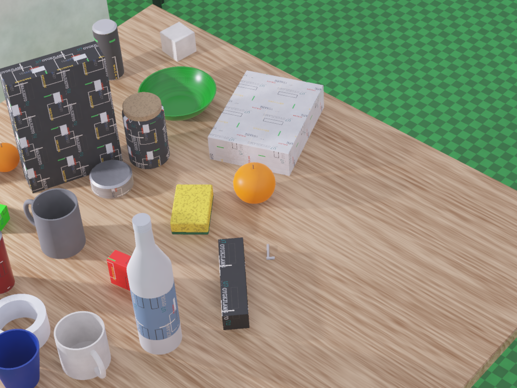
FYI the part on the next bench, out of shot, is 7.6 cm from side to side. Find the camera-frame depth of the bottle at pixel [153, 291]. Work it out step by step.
Actual size ≈ 7.4 cm
Opposite edges: (130, 287), (173, 280)
Apparent size = √((173 - 130)² + (287 - 280)²) = 44 px
Focal length ≈ 1280 px
Distance = focal length · actual size / apparent size = 1280 · 7.4 / 44 = 215.3 cm
